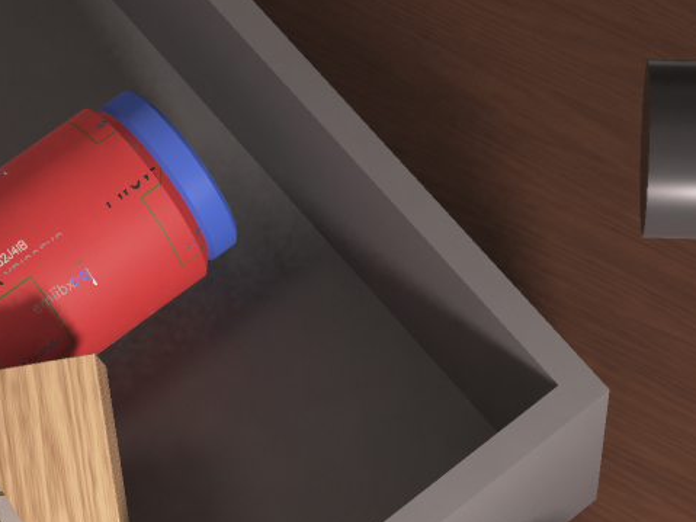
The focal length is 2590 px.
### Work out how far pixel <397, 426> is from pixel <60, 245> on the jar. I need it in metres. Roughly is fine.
Around 0.16m.

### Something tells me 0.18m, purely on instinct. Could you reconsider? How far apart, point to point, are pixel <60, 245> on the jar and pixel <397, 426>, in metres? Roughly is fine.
Around 0.16m.

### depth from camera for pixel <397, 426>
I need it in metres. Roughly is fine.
Around 1.07m.

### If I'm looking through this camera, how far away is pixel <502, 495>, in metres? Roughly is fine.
Around 0.95m.

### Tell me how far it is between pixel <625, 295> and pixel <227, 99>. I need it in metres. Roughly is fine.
Around 0.19m.

